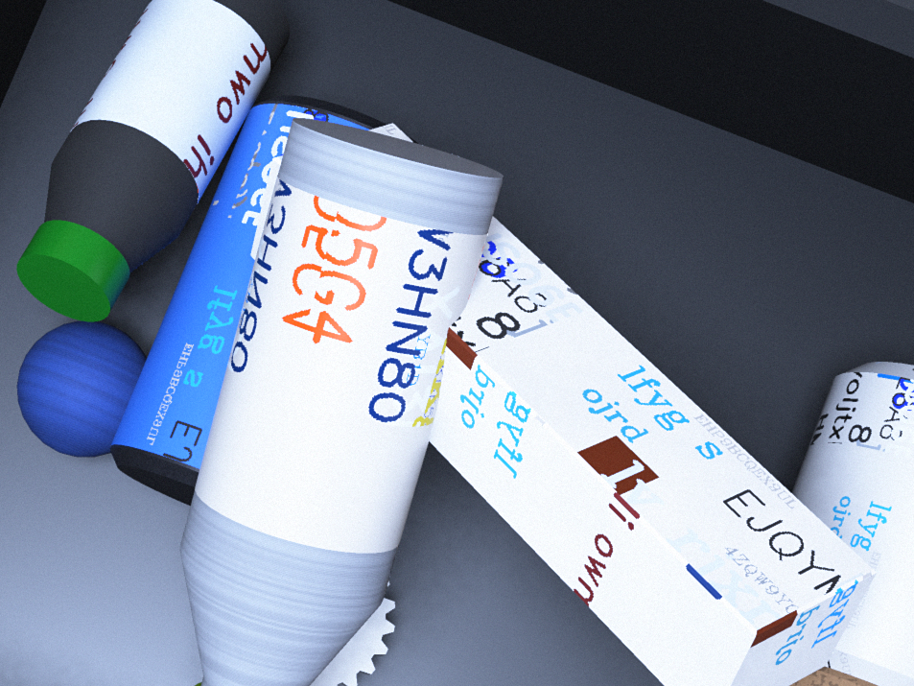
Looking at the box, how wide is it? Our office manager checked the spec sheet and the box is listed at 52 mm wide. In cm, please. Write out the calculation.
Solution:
Actual size: about 5.2 cm (from the question)
No estimate is needed, so the answer is 5.2 cm.
